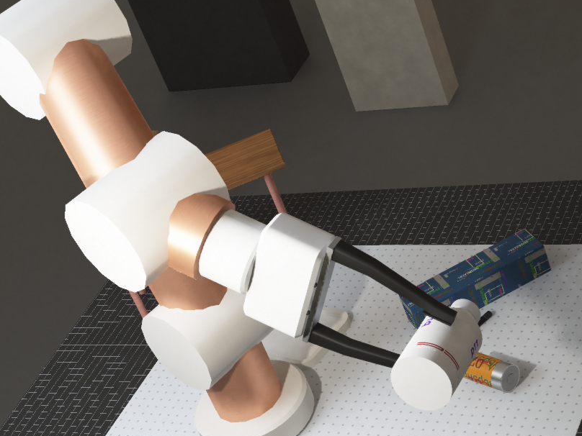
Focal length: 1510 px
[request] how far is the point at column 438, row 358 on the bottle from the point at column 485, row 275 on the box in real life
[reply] approx. 1.6 feet
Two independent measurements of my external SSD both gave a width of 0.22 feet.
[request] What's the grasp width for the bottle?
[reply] approx. 0.2 feet
